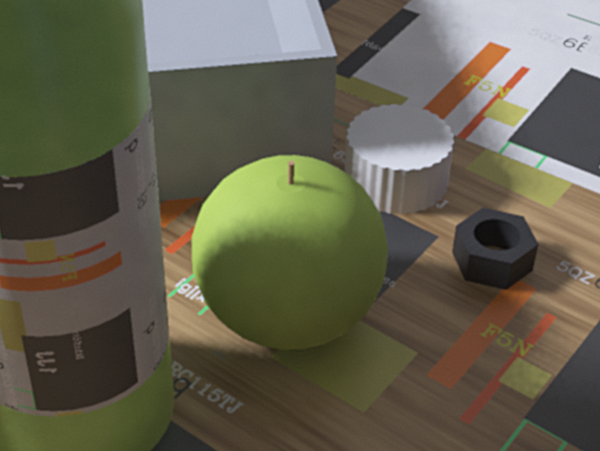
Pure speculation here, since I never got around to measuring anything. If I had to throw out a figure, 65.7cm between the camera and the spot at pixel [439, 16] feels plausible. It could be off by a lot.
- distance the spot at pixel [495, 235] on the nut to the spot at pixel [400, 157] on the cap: 5.6cm.
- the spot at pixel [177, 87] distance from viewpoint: 51.6cm.
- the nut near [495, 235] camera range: 53.5cm.
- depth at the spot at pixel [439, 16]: 68.3cm.
